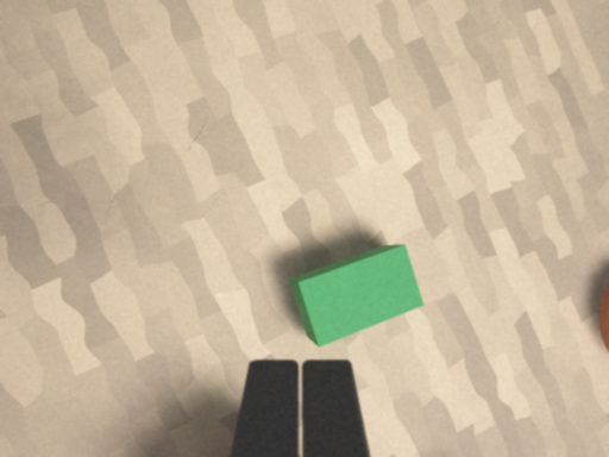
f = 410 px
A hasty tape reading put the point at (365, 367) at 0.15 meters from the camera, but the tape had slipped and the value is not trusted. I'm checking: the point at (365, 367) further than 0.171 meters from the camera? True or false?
True
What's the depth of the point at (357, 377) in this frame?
~0.201 meters
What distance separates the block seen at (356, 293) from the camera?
~0.18 meters
